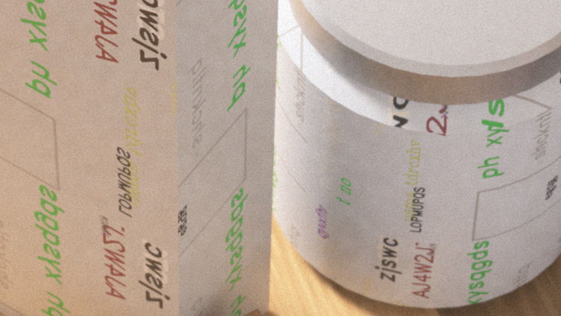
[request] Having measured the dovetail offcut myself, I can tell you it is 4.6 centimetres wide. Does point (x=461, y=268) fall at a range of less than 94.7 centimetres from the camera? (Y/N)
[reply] Y.
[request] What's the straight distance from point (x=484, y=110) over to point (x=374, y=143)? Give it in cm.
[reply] About 2.9 centimetres.
